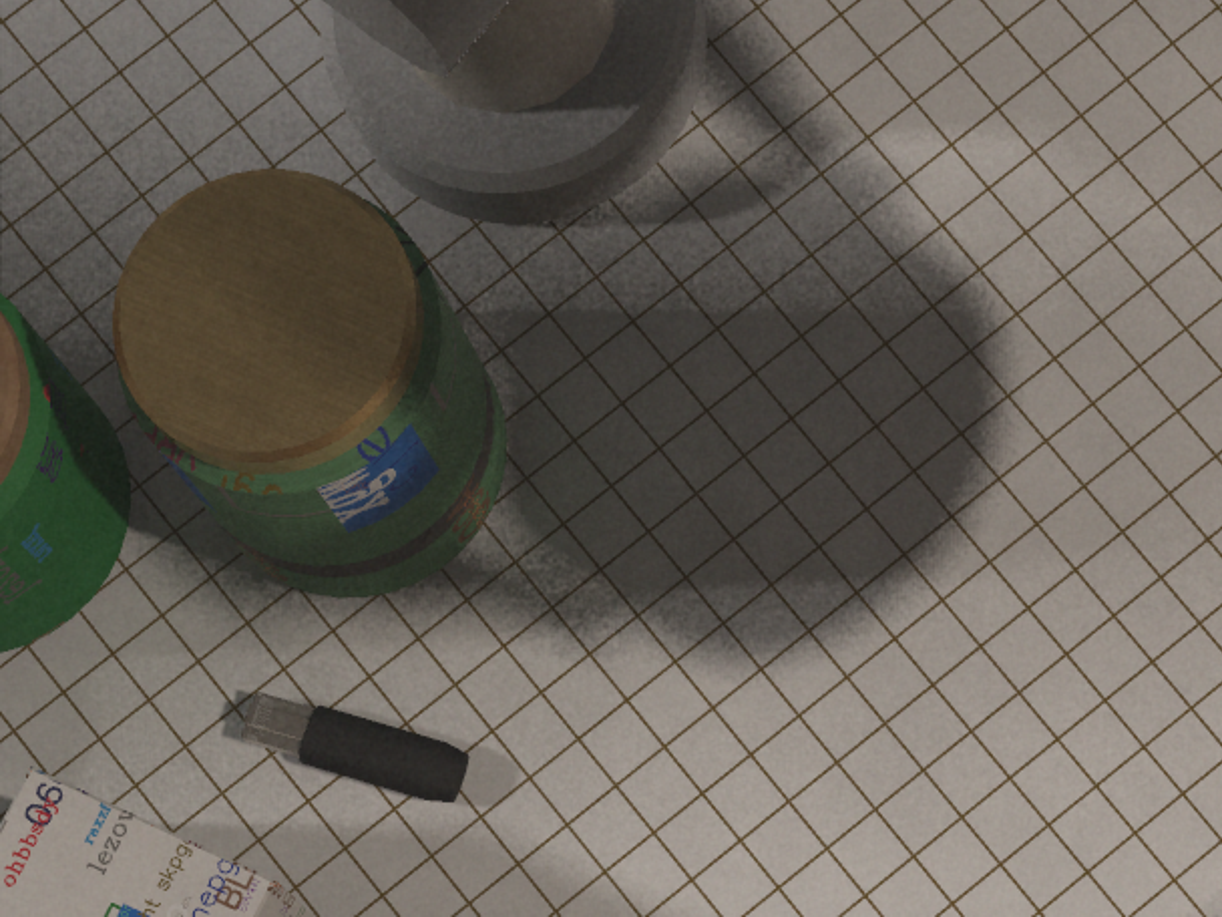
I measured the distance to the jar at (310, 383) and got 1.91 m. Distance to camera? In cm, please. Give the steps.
Depth = 191.0 cm (given)
No estimate is needed, so the answer is 191.0 cm.
